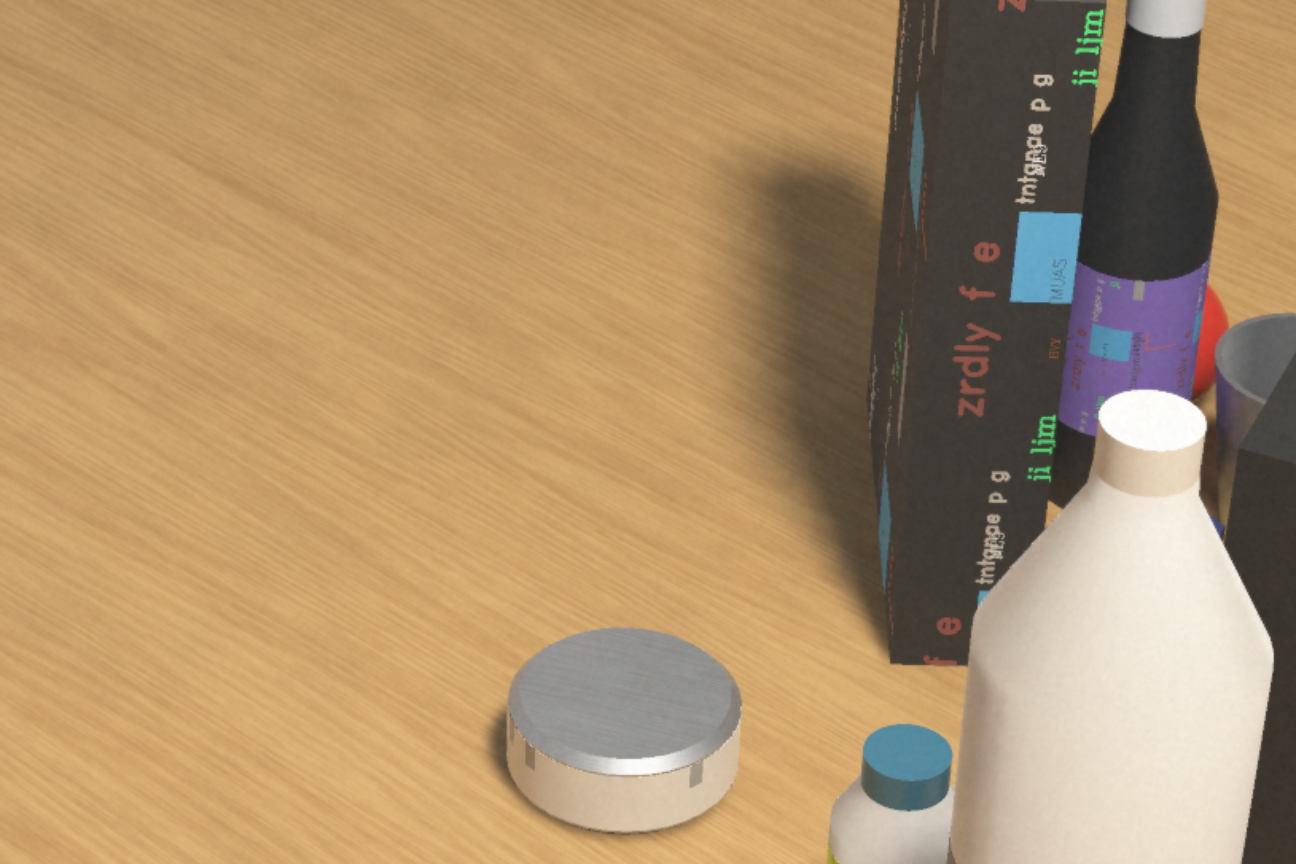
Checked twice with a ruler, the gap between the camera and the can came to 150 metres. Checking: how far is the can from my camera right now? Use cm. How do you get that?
150 metres can't be right, so I'll go by the picture.
Actual size: about 8.3 cm
Edge pixels: (508, 725), (739, 735)
Size in the image = sqrt((739 - 508)^2 + (735 - 725)^2) = 231 px
Focal length: about 3920 px
Distance from the camera = focal length * actual size / size in the image = 3920 * 8.3 / 231 = 140.8 cm
